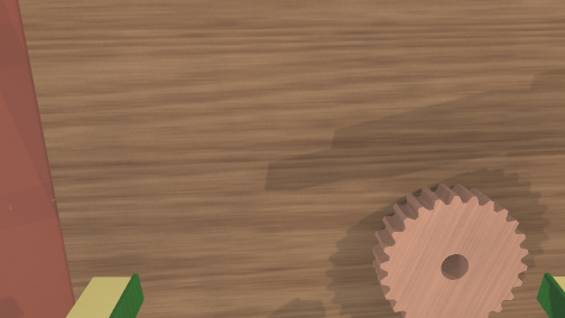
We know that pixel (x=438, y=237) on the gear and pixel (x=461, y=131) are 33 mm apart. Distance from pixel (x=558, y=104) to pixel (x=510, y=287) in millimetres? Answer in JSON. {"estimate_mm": 58}
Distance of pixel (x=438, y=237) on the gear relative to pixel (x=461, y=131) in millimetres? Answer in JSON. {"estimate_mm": 33}
